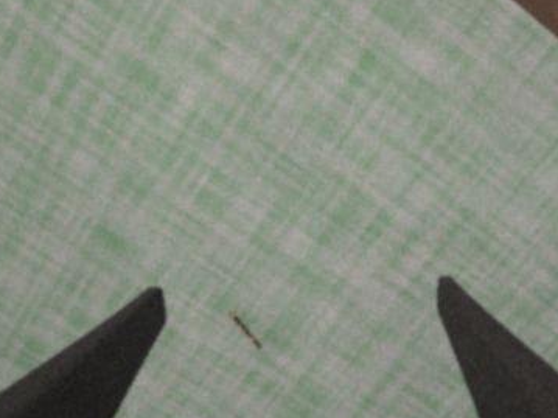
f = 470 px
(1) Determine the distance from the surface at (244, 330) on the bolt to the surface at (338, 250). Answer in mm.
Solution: Approx. 66 mm.
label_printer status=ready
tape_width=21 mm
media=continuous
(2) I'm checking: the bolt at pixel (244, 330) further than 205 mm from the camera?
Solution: Yep.
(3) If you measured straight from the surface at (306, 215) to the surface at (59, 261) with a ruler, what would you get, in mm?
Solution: Approx. 131 mm.
